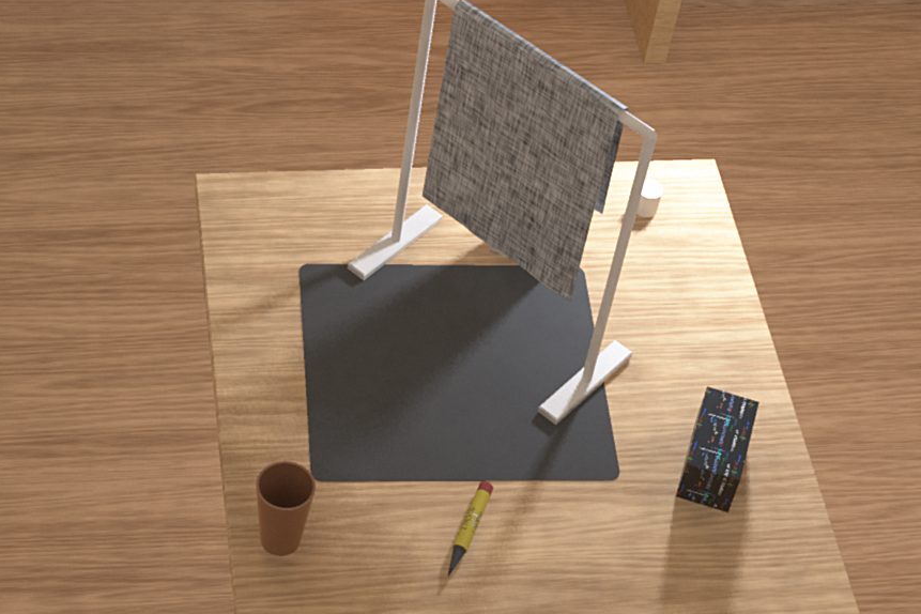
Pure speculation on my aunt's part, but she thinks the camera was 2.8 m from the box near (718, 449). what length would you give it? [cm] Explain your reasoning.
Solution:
Depth ≈ 264.1 cm
Endpoints: (703, 503), (732, 394)
Span in pixels = √((732 − 703)² + (503 − 394)²) = 113 px
Focal length ≈ 2110 px
Real span = depth × span in pixels / focal length = 264.1 × 113 / 2110 = 14.1 cm
